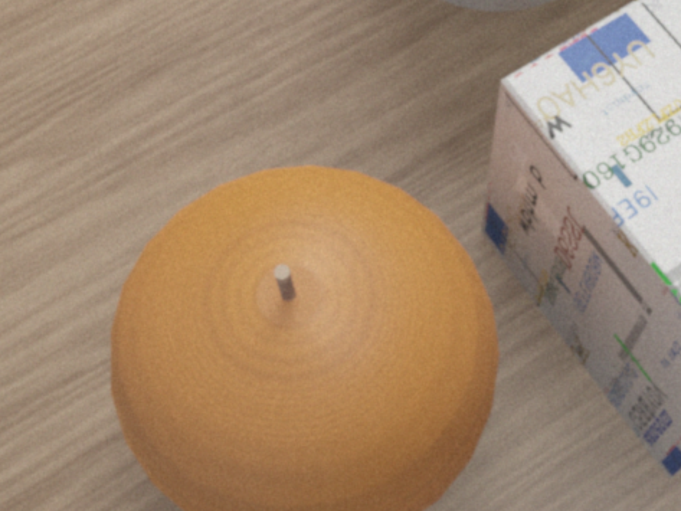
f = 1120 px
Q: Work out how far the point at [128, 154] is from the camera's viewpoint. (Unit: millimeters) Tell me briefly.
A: 276 millimeters.
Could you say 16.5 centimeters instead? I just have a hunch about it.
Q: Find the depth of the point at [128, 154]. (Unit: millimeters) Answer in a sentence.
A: I'd estimate 276 millimeters.
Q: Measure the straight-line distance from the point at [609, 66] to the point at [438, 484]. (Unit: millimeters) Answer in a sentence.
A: That's roughly 81 millimeters.
